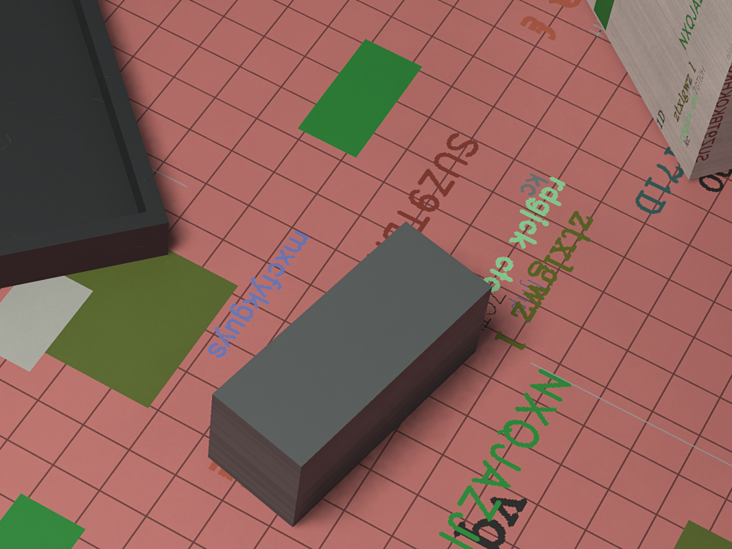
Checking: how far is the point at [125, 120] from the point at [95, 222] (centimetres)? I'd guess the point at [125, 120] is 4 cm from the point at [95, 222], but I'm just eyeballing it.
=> 3
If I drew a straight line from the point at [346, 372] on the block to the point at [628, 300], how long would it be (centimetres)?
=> 8.3
